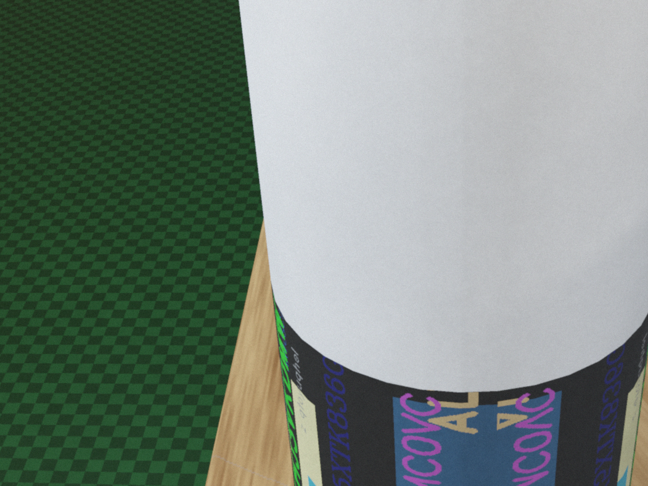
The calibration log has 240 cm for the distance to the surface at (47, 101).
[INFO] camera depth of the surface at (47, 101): 240 cm.
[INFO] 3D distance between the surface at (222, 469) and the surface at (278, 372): 5.8 cm.
